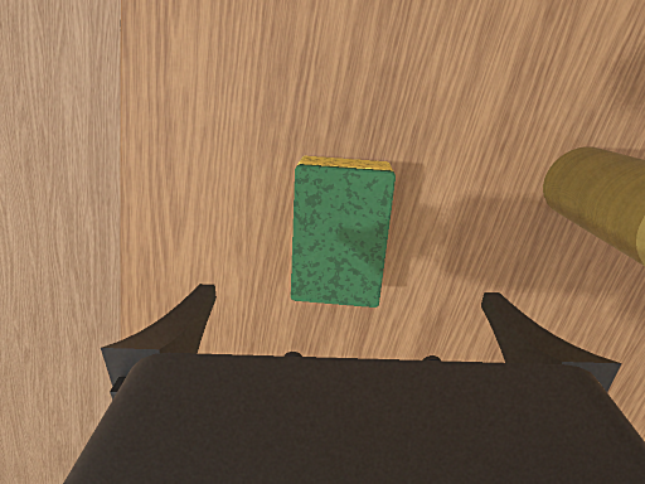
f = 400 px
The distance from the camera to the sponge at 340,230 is 23 cm.
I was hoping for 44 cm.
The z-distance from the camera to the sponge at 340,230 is 23 cm.
